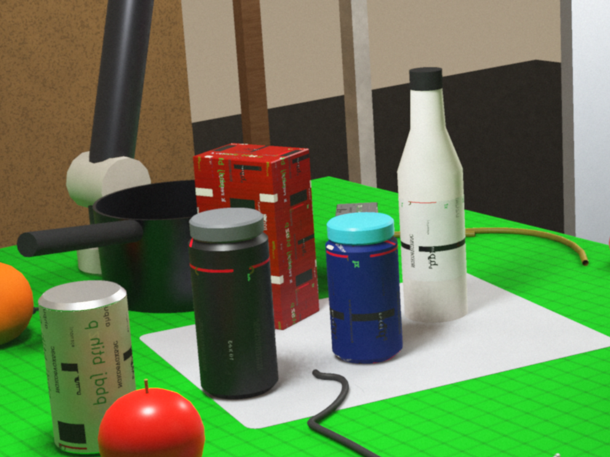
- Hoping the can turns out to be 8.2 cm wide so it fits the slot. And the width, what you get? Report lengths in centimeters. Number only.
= 6.5
